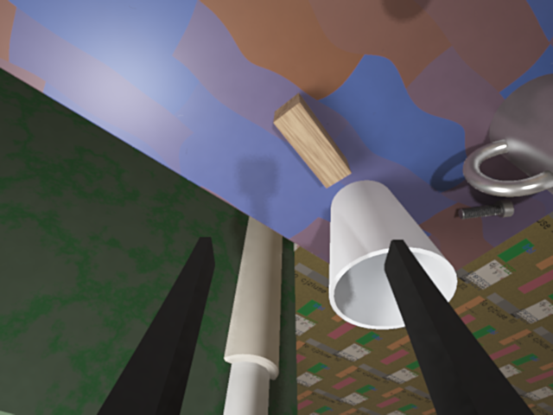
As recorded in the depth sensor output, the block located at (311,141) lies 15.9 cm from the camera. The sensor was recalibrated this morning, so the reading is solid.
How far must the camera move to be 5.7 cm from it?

10.2 cm

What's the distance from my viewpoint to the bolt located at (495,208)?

approx. 19.2 cm

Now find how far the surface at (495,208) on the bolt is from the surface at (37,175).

approx. 39.5 cm

